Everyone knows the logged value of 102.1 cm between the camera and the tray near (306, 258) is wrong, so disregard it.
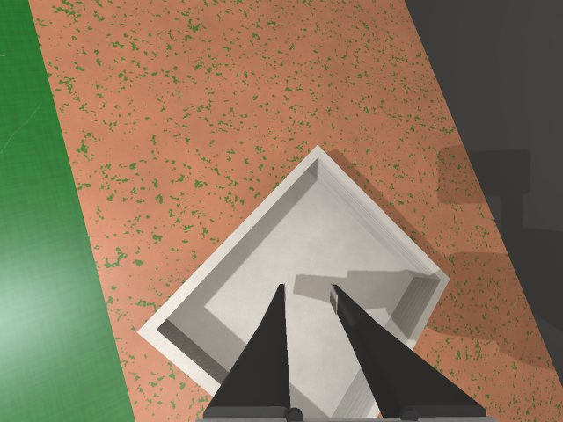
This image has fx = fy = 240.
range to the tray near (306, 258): 20.2 cm
